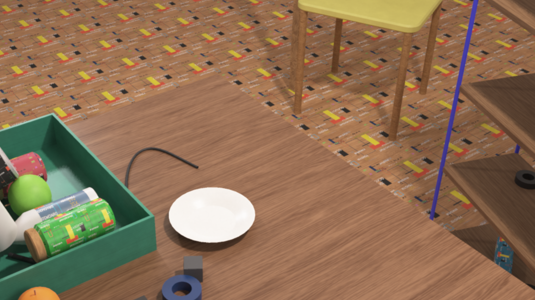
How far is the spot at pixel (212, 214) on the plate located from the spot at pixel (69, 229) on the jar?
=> 28.1 centimetres
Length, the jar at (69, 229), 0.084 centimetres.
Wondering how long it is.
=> About 14.3 centimetres, going by the photo. Is 0.084 centimetres a typo?
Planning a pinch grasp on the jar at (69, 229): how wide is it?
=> 5.8 centimetres
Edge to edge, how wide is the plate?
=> 15.3 centimetres
